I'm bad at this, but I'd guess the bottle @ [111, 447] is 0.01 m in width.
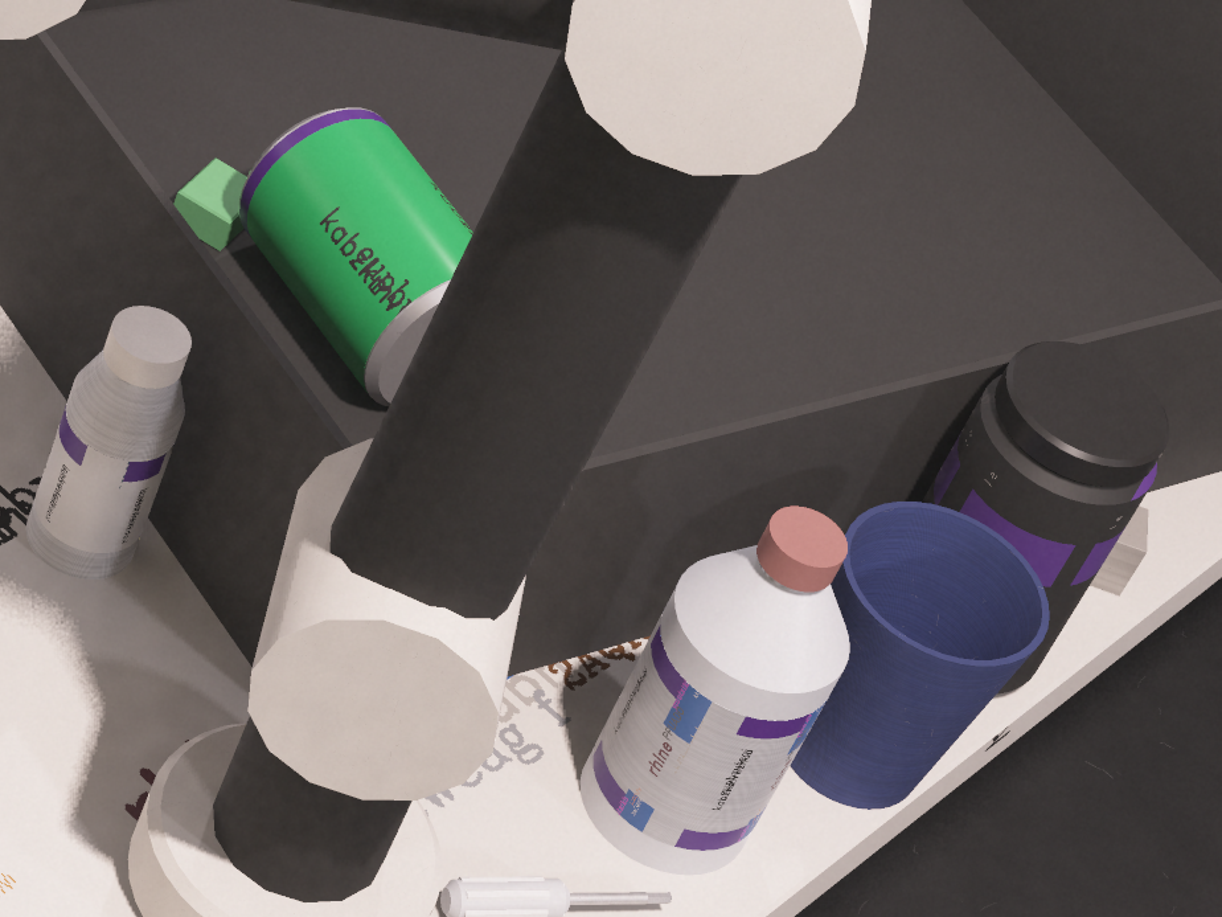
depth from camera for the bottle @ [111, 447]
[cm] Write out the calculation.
Real size ~ 4.2 cm
Edges: (59, 423), (166, 460)
Apparent size = sqrt((166 - 59)**2 + (460 - 423)**2) = 113 px
Focal length ~ 3880 px
Distance = focal length * real size / apparent size = 3880 * 4.2 / 113 = 144.2 cm
